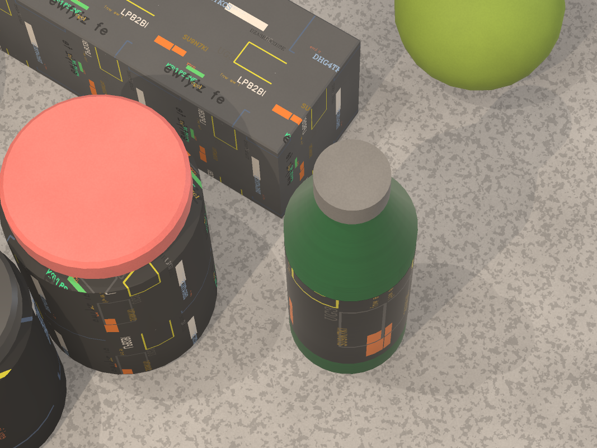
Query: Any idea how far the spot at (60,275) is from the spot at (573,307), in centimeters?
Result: It comes to 25.1 centimetres.
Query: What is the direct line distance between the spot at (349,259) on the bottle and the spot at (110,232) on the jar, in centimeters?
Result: 9.5 centimetres or so.
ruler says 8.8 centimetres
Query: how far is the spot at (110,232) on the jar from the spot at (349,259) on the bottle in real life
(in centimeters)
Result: No need to estimate: it's 8.8 centimetres.
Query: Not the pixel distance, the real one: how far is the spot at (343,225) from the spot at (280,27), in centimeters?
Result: It comes to 13.5 centimetres.
